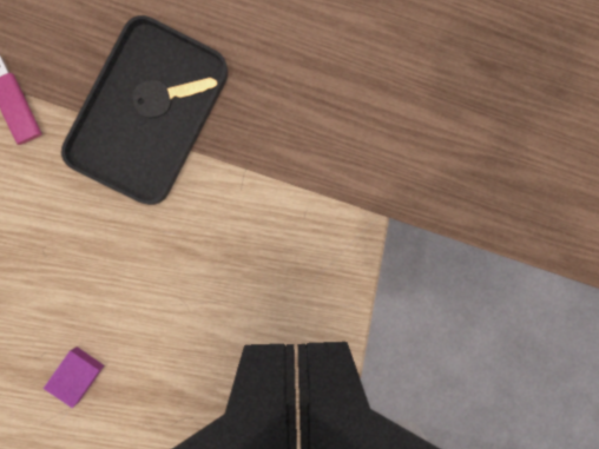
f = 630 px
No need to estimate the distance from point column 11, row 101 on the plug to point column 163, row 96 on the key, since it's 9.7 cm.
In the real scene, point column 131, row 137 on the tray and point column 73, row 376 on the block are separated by 15.7 cm, point to point.
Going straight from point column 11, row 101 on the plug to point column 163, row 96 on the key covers 9.7 cm.
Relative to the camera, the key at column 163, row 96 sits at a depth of 41.1 cm.
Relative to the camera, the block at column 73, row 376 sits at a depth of 40.3 cm.
